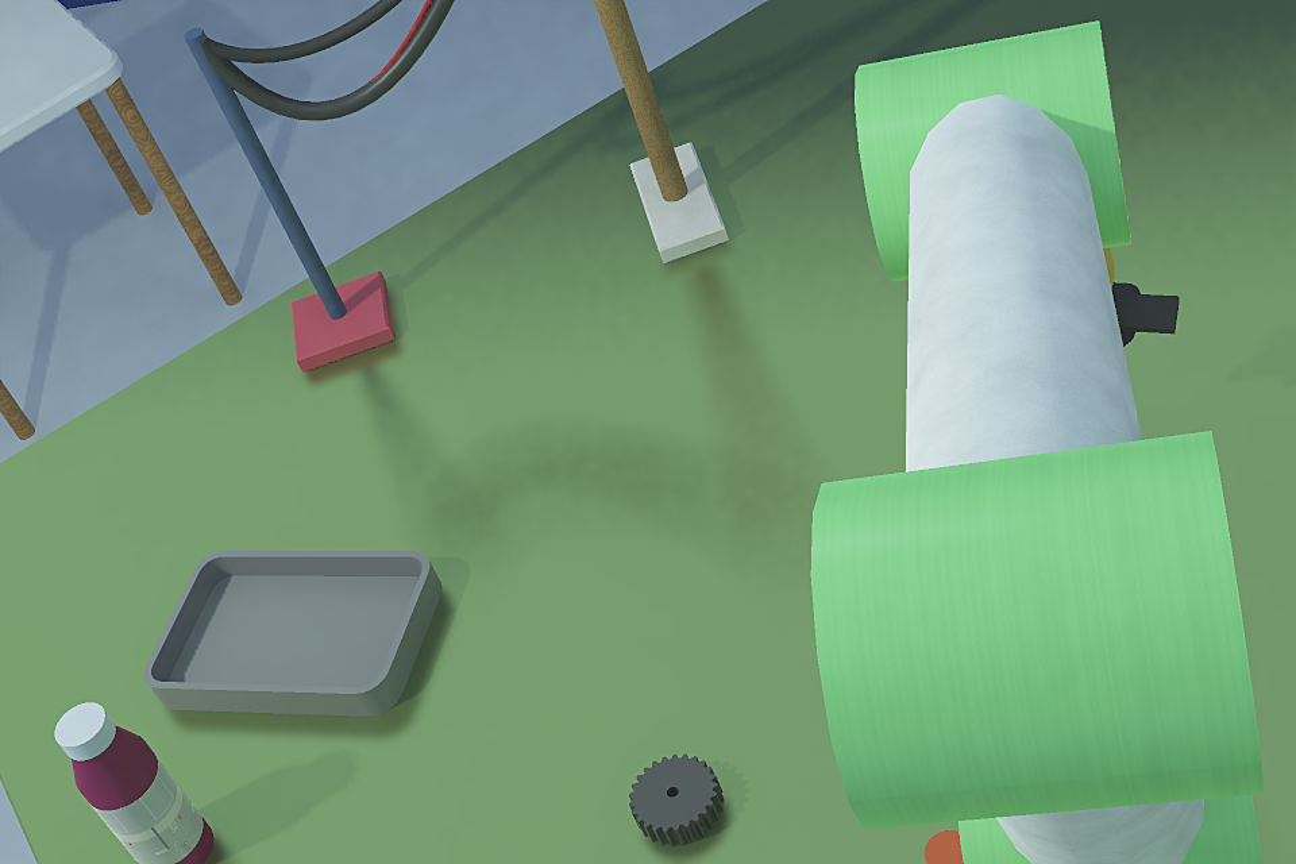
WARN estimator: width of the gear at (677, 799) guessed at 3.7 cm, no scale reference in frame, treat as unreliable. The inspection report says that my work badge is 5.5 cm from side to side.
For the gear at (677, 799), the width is 4.9 cm.
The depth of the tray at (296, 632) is 126.9 cm.
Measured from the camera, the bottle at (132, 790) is 110.1 cm away.
